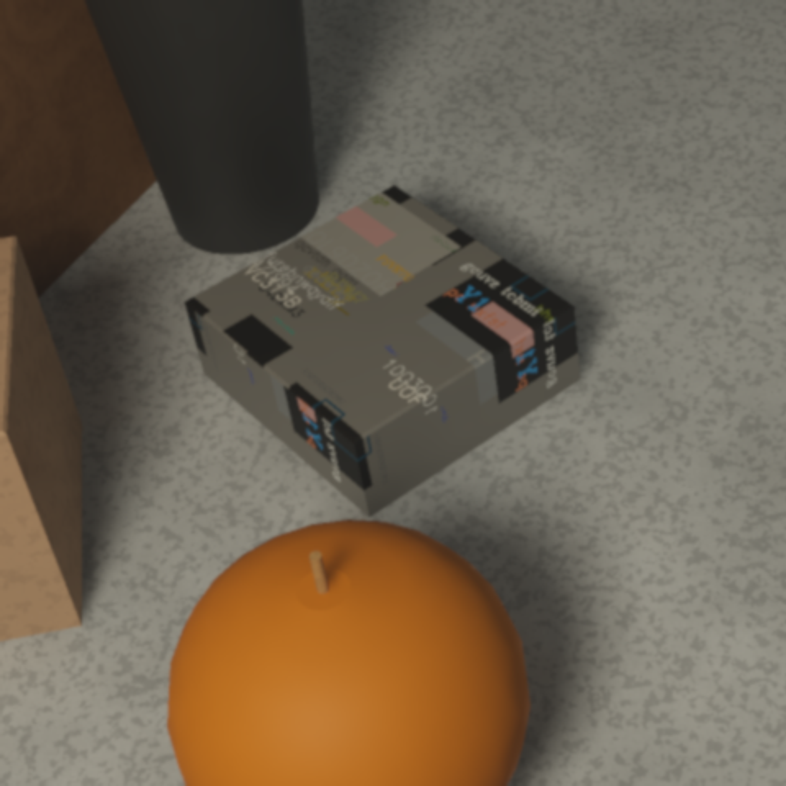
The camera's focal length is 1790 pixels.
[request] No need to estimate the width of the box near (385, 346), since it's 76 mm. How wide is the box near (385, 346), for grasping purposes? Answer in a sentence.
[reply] For the box near (385, 346), the width is 76 mm.
